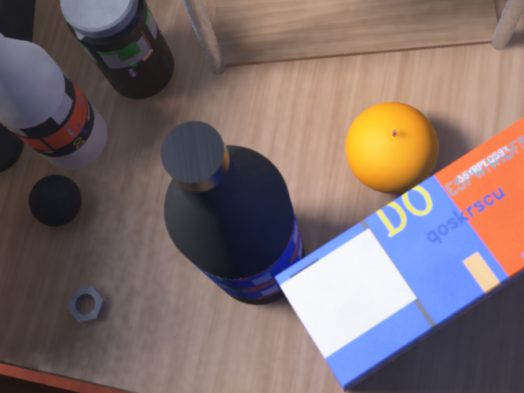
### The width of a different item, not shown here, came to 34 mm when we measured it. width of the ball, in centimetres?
roughly 4.2 cm

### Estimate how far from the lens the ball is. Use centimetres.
roughly 65.2 cm

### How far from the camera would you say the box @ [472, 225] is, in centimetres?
roughly 35.7 cm

